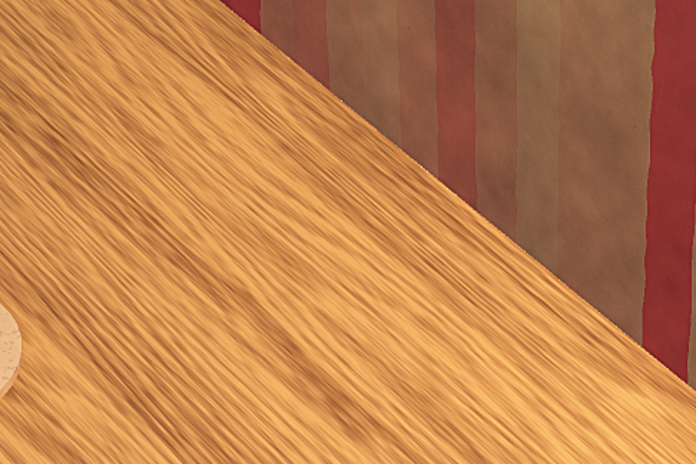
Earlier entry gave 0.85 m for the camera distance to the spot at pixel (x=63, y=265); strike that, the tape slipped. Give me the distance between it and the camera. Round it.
1.17 m
